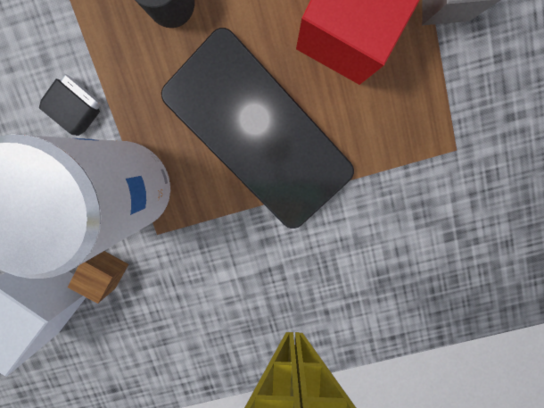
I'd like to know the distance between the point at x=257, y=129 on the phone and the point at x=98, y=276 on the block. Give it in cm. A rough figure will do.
18
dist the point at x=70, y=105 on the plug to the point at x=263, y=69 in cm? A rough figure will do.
15
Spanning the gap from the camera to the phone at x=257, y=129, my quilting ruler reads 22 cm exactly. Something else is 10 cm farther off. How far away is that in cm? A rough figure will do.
32
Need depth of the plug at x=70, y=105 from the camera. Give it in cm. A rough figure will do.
22
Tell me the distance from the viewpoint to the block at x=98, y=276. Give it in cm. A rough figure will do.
23
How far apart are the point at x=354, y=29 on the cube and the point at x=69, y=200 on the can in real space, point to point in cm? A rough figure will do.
17
